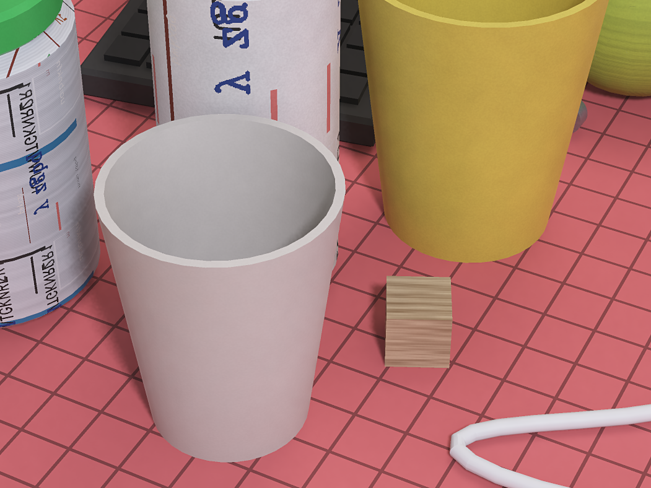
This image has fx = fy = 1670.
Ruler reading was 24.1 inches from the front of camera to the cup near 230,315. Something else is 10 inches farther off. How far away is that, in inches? 34.1 inches
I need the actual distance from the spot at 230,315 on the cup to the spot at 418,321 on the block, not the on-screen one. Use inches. 4.6 inches
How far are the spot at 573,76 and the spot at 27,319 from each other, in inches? 10.2 inches
